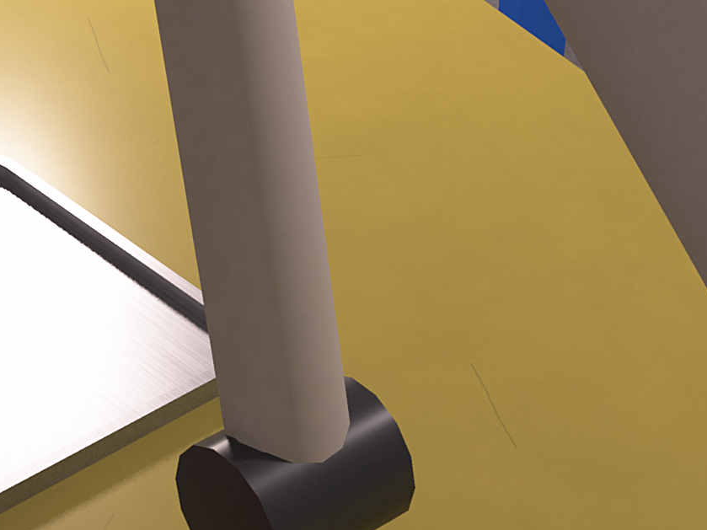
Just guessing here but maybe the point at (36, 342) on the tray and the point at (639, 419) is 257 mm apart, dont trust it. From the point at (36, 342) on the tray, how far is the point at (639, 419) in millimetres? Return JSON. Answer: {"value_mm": 283}
